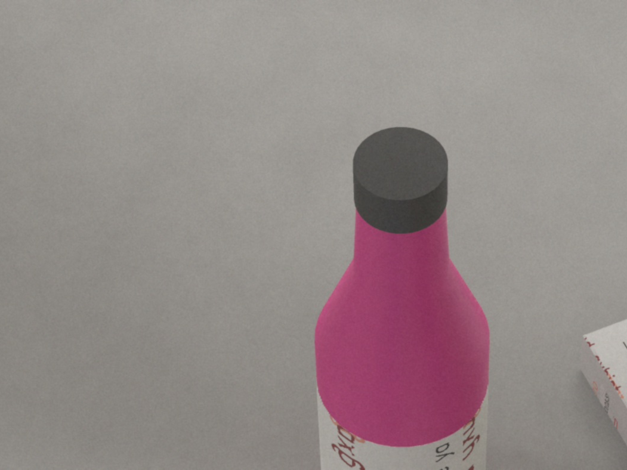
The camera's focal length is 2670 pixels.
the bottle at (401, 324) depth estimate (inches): 35
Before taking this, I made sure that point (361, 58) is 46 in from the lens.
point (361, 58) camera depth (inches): 46
